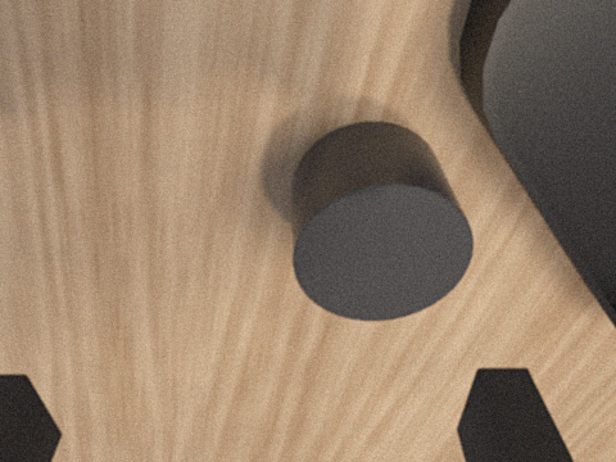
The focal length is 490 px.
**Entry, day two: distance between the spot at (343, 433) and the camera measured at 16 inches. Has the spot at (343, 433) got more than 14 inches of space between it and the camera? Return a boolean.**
true

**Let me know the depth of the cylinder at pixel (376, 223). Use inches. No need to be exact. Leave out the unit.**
8

